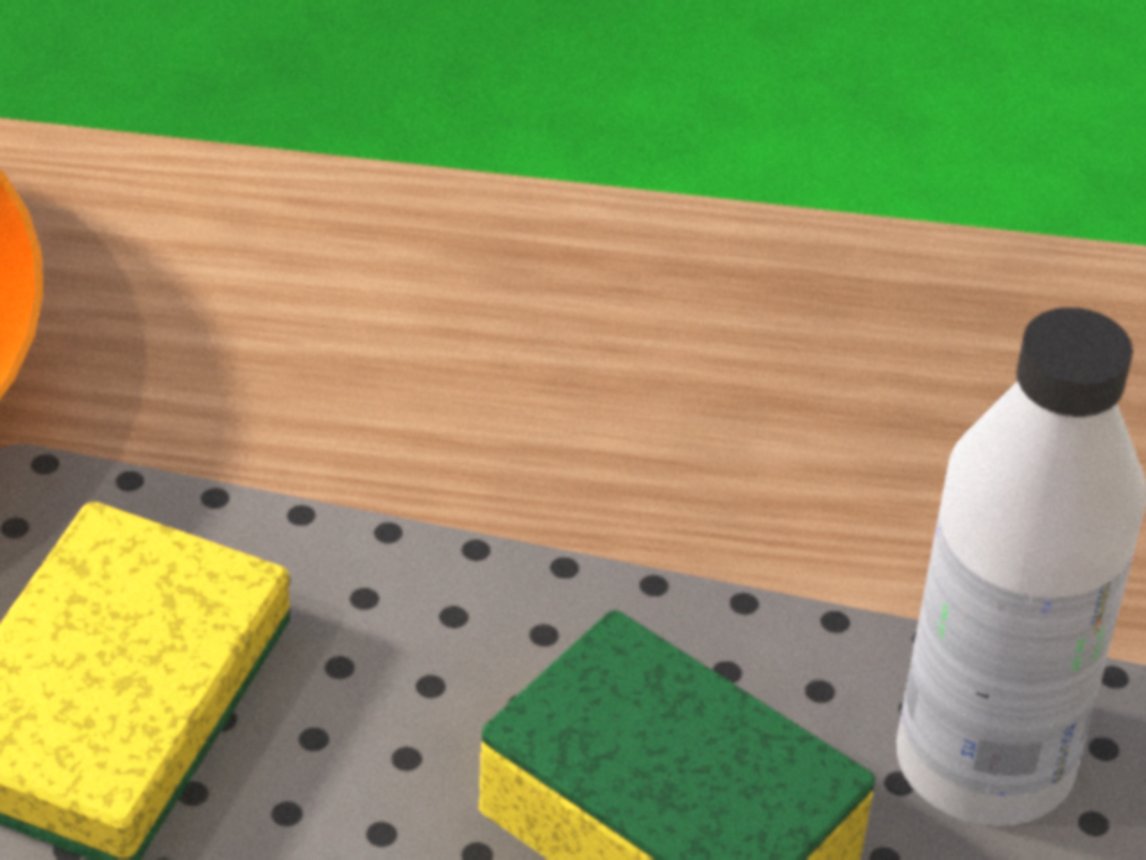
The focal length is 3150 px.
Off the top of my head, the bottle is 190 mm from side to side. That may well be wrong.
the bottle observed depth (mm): 891
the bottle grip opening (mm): 55
